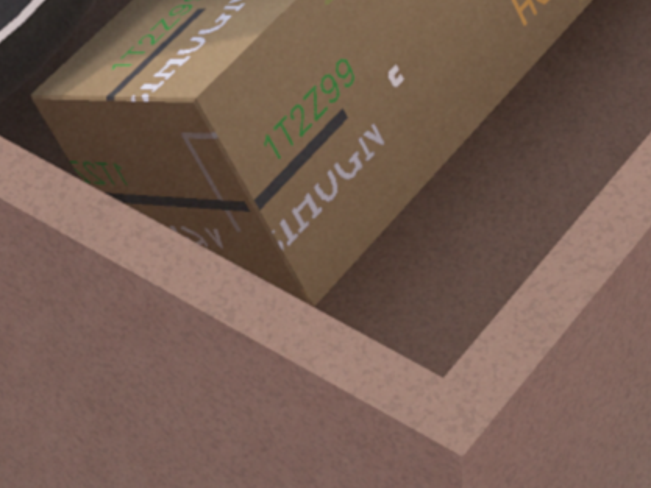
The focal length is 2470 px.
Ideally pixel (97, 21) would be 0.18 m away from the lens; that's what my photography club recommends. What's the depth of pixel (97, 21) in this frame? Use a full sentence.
The scene depth at pixel (97, 21) is 0.751 m.
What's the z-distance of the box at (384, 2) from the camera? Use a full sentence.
The box at (384, 2) has a depth from the camera of 0.645 m.
